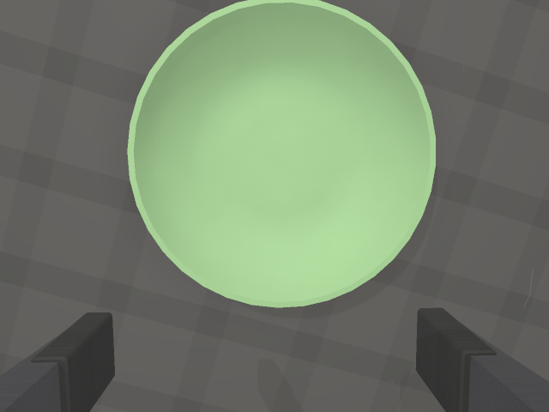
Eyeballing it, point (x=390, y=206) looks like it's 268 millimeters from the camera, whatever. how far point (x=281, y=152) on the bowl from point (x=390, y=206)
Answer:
~67 millimeters
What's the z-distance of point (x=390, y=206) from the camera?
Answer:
~237 millimeters
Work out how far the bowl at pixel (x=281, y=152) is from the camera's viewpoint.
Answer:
~244 millimeters
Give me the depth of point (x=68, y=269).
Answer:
~250 millimeters
